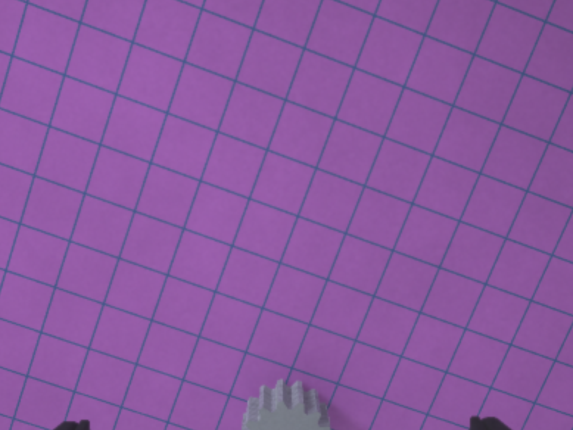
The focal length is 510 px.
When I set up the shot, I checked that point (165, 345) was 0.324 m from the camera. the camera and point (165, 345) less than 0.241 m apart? Nope.
